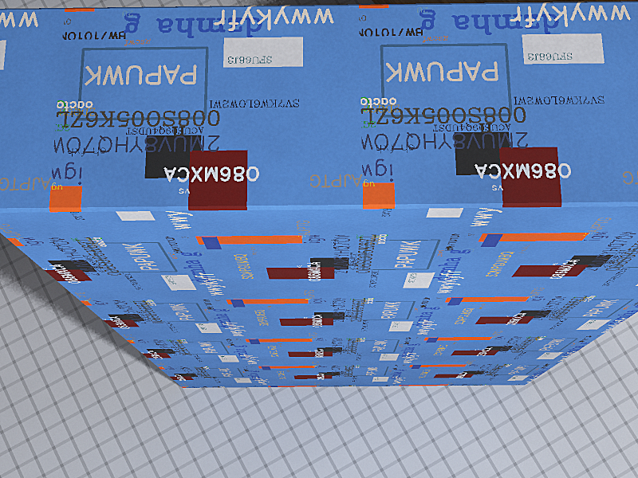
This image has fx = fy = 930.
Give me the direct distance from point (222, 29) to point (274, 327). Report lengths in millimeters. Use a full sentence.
The 3D distance between point (222, 29) and point (274, 327) comes to 145 millimetres.
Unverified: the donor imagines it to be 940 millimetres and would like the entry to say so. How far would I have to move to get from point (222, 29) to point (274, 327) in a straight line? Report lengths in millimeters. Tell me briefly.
Straight-line distance, point (222, 29) to point (274, 327): 145 millimetres.
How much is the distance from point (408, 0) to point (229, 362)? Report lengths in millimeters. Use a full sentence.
The direct distance between point (408, 0) and point (229, 362) works out to 235 millimetres.
